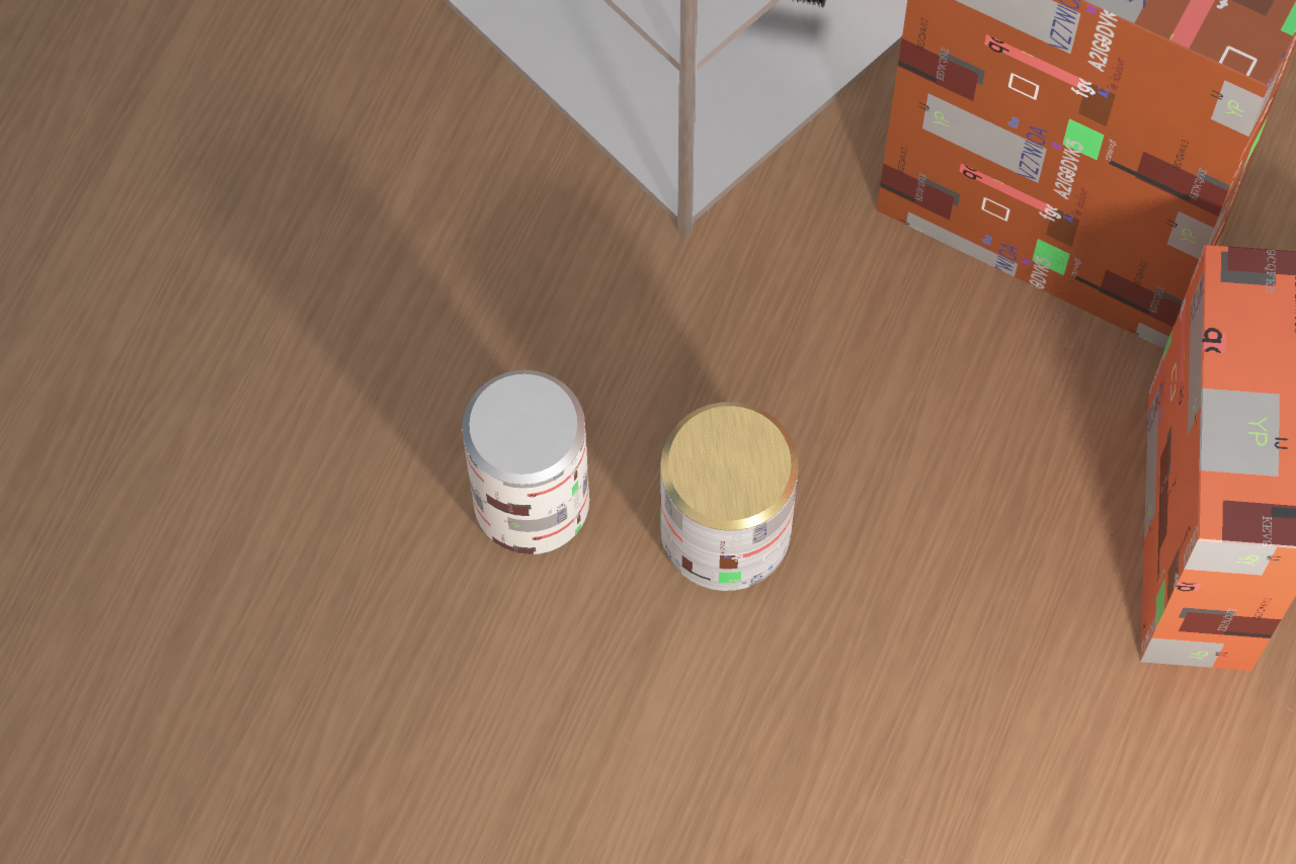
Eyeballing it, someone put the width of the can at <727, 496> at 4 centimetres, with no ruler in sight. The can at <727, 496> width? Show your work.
Distance from the camera ≈ 170.8 cm
Edge pixels: (661, 496), (795, 496)
Size in the image = 795 - 661 = 134 px
Focal length ≈ 3190 px
True size = distance from the camera × size in the image / focal length = 170.8 × 134 / 3190 = 7.2 cm
